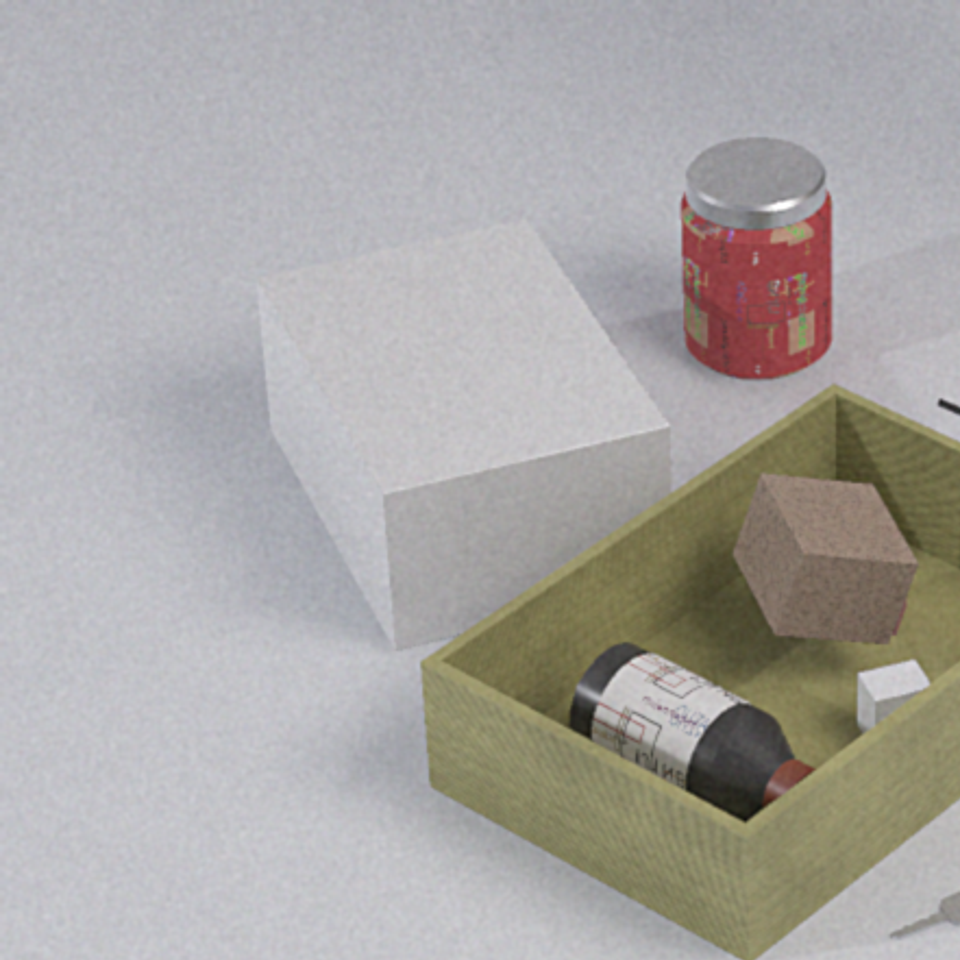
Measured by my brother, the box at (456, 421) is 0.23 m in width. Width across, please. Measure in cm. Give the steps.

True size = 23.0 cm, as given
No estimate is needed, so the answer is 23.0 cm.
